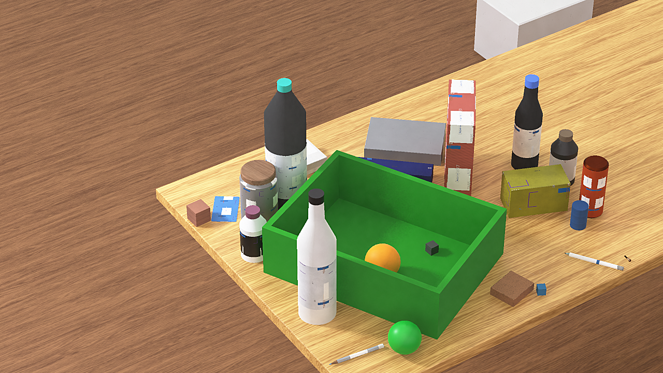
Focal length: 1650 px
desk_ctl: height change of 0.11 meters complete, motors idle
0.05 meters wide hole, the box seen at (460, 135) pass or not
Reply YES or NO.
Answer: NO.
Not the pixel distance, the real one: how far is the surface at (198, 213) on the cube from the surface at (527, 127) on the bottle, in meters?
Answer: 0.73
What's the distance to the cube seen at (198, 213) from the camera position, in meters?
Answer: 3.48
